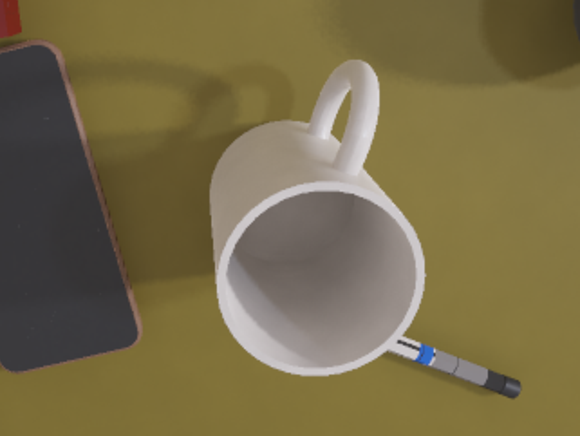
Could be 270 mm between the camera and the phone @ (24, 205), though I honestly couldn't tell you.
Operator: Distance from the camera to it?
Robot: ~351 mm
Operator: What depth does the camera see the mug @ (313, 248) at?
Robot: ~380 mm
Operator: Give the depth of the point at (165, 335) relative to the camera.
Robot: ~389 mm
